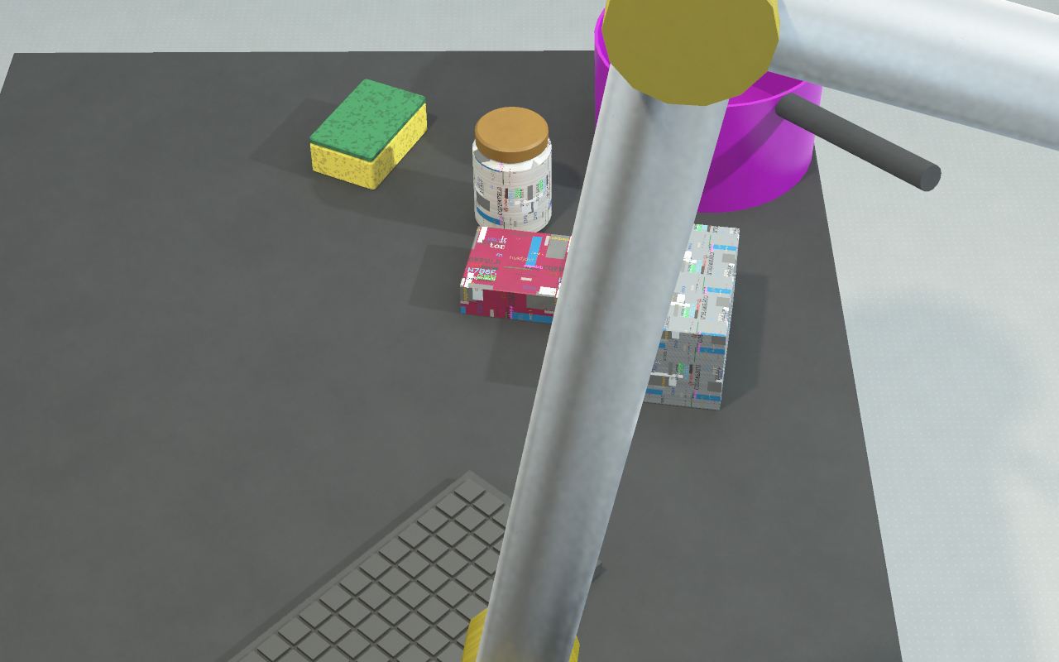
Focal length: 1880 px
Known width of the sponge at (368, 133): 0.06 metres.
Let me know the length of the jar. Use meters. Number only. 0.08
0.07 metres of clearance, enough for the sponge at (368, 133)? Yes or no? yes
